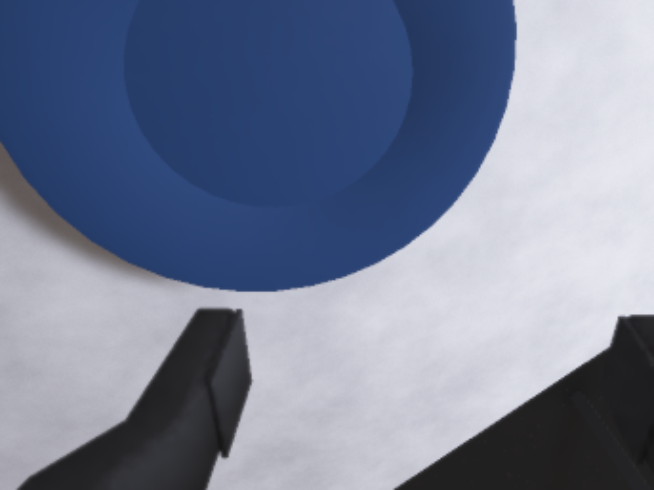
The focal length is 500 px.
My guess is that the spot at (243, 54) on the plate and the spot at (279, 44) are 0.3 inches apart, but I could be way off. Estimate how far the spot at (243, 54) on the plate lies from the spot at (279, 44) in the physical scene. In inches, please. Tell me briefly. roughly 0.6 inches
